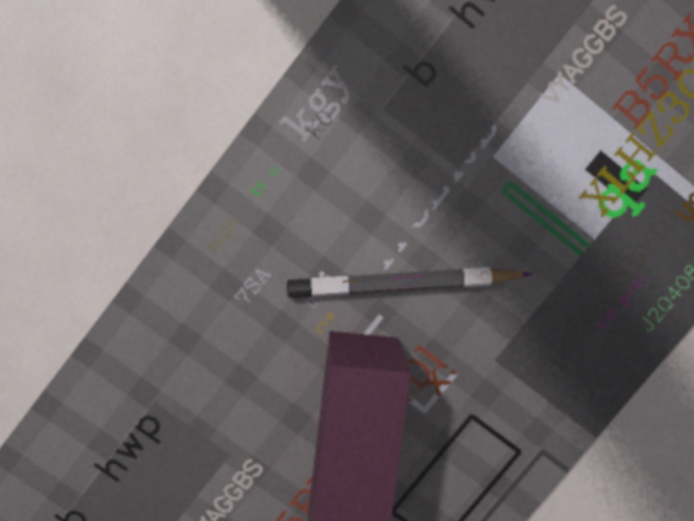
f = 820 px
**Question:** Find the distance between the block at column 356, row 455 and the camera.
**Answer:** roughly 37.8 centimeters

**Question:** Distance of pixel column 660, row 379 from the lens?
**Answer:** roughly 43.8 centimeters

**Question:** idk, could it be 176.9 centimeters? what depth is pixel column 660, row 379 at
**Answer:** roughly 43.8 centimeters

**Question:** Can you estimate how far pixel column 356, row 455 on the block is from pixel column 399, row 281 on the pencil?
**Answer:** roughly 8.7 centimeters

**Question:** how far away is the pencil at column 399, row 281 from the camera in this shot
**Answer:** roughly 40.9 centimeters

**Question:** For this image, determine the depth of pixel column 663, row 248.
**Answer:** roughly 42.1 centimeters

